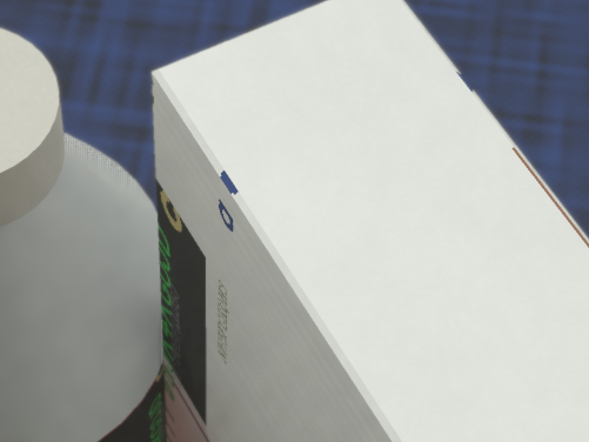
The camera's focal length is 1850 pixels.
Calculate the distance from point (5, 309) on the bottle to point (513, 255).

8.6 centimeters

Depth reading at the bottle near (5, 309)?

28.3 centimeters

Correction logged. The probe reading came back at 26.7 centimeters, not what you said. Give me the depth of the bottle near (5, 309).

26.7 centimeters

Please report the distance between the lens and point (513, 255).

22.3 centimeters

